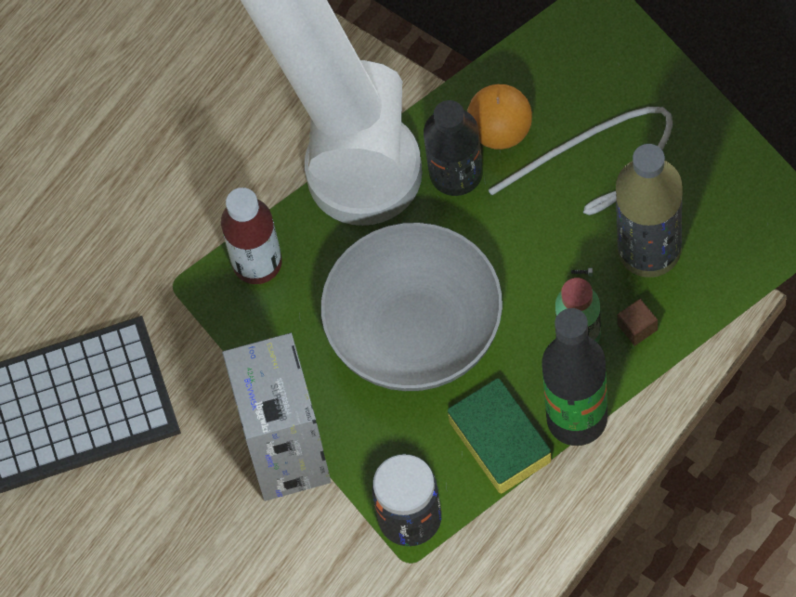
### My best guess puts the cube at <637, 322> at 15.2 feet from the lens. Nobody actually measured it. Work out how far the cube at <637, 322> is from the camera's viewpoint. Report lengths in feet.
Approx. 11.2 feet.

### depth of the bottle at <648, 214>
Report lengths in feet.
Approx. 10.9 feet.

